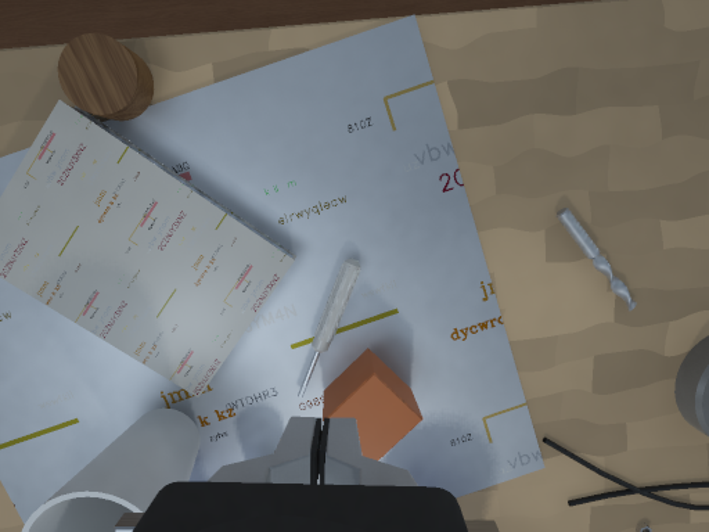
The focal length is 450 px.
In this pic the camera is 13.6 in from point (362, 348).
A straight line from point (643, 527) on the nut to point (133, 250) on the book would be 18.3 in long.
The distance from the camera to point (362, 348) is 13.6 in.
